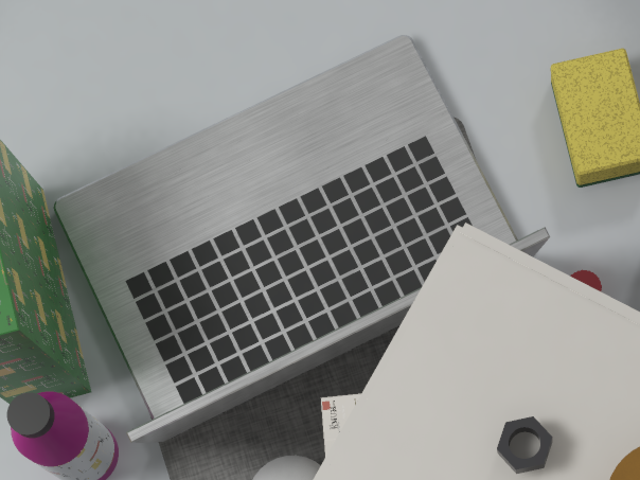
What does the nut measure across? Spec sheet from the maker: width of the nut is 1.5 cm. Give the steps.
Actual size = 1.5 cm (from the question)
There's nothing to calculate: the width is 1.5 cm.
